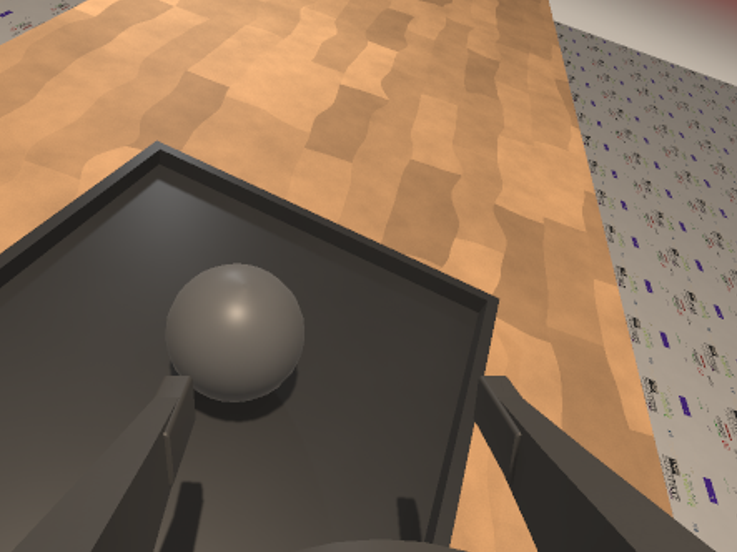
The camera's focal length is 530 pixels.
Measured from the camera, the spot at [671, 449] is 1496 millimeters away.
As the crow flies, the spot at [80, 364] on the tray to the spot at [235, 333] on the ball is 93 millimeters.
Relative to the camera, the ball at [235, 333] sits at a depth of 220 millimeters.
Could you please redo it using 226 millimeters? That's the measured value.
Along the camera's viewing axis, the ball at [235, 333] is 226 millimeters out.
